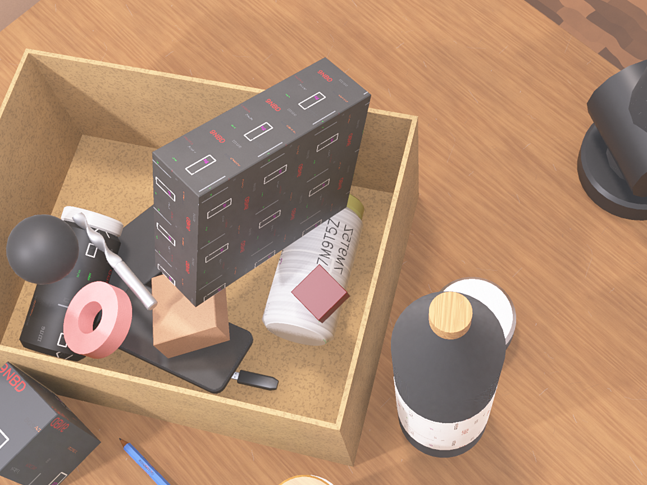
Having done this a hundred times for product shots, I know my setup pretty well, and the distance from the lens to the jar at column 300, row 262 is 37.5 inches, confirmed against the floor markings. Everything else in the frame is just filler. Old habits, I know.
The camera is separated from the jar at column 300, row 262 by 37.5 inches.
